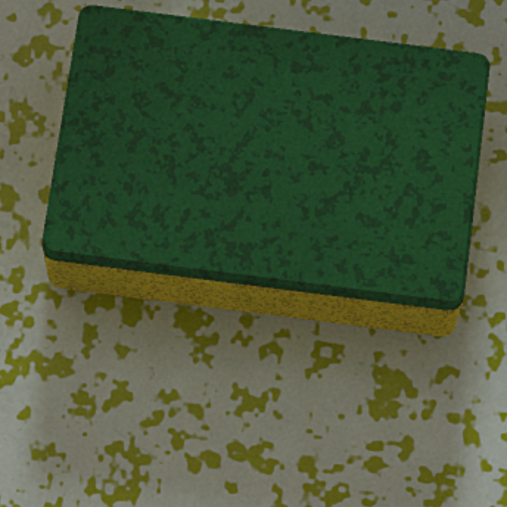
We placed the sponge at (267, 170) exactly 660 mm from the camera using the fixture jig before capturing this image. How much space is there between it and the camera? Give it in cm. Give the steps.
Depth: about 66.0 cm (your figure)
There's nothing to calculate: the depth is 66.0 cm.
